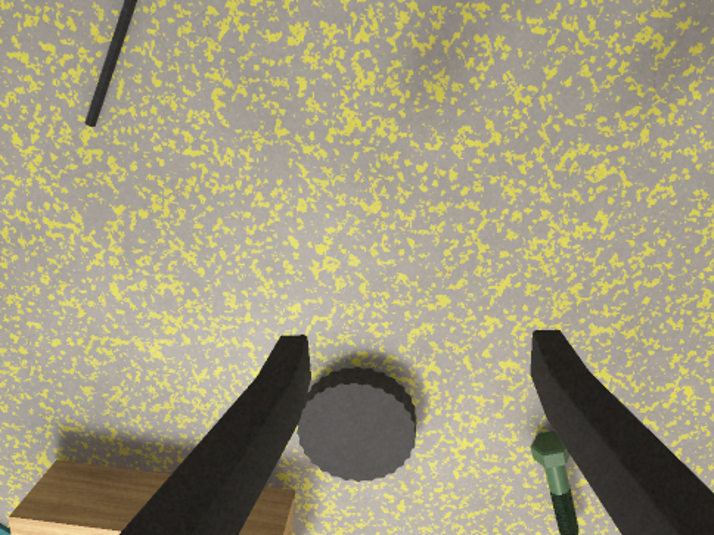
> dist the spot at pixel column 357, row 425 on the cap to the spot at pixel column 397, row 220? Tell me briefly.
About 9.6 cm.
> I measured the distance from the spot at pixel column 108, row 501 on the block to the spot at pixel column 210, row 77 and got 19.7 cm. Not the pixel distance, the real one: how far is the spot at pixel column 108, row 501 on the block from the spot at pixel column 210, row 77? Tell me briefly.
The answer is 19.7 cm.
